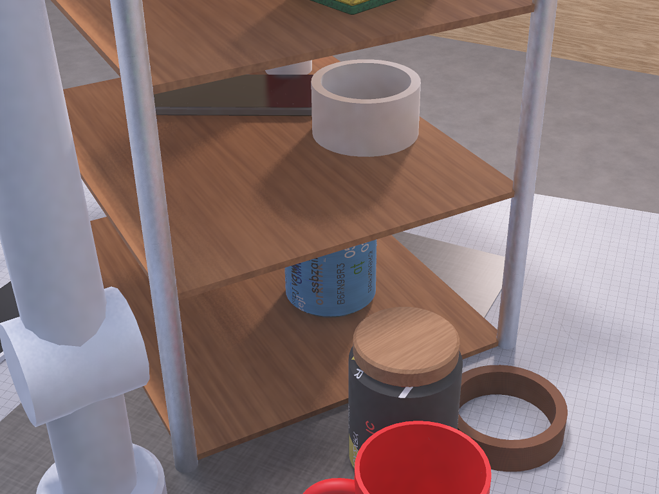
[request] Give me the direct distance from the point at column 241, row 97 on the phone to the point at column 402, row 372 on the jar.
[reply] About 35.5 centimetres.
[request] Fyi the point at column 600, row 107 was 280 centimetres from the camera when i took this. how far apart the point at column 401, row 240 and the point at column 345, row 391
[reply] About 23.8 centimetres.
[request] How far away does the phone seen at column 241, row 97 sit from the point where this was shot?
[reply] About 87.2 centimetres.
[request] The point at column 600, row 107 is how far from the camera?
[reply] 280 centimetres.
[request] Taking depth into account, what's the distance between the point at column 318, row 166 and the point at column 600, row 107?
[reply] About 219.9 centimetres.
